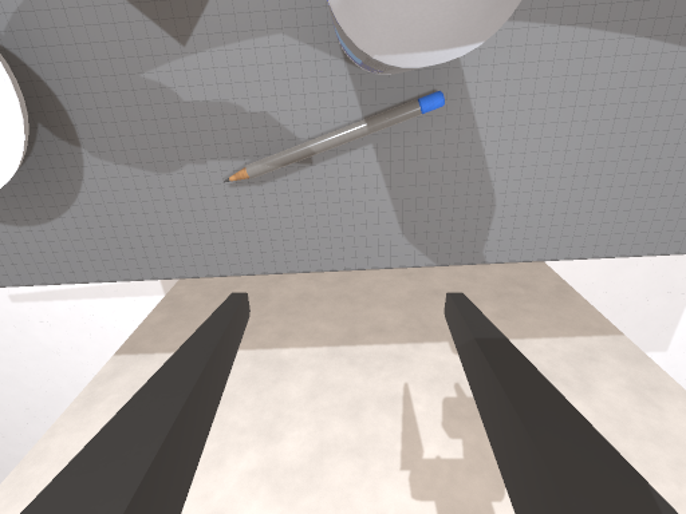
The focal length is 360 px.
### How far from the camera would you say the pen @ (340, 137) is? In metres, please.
The camera sees the pen @ (340, 137) at a depth of 0.221 m.

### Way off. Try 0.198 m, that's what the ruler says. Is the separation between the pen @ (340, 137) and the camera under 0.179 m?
no

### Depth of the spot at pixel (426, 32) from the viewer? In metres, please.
Relative to the camera, the spot at pixel (426, 32) sits at a depth of 0.084 m.

